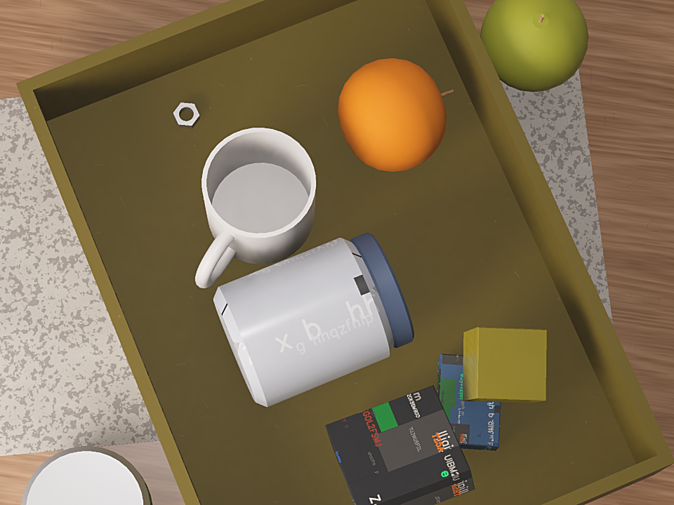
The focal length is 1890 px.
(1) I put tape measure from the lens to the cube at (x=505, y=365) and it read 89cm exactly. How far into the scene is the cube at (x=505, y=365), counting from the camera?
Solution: 89cm
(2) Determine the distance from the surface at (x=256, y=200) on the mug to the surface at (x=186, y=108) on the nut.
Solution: 6cm
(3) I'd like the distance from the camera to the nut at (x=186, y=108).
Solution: 96cm
